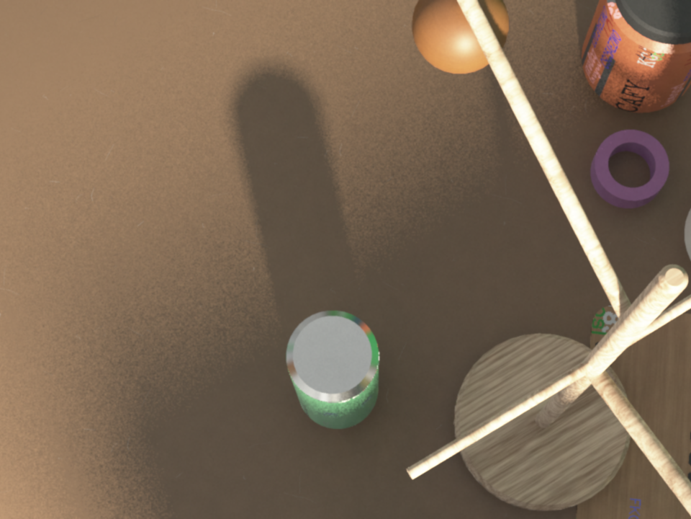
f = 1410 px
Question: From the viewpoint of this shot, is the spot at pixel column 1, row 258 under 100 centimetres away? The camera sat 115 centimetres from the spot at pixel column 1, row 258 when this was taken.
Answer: No.

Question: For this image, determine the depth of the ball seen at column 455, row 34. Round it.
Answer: Roughly 69 centimetres.

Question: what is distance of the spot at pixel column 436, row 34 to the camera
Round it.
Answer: Roughly 70 centimetres.

